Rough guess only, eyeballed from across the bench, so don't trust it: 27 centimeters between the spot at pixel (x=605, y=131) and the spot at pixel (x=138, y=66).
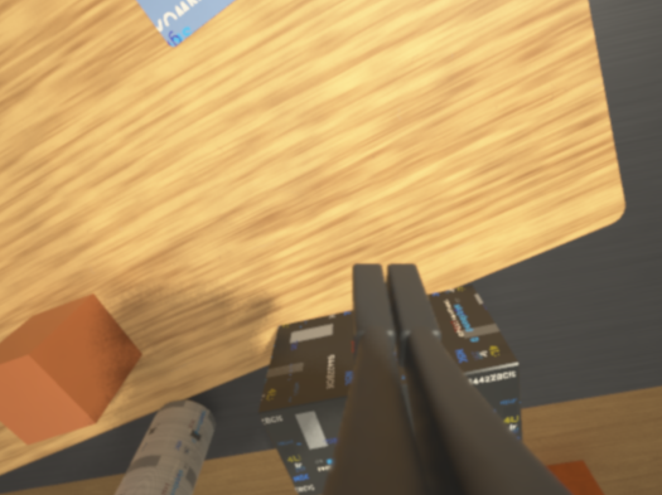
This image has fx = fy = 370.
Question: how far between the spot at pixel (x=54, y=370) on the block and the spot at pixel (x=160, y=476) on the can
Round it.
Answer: 11 centimeters

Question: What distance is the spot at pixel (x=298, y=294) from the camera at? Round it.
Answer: 30 centimeters

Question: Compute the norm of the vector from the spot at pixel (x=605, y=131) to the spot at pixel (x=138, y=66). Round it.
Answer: 30 centimeters

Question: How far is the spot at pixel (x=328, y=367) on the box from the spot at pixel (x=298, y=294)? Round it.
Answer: 7 centimeters

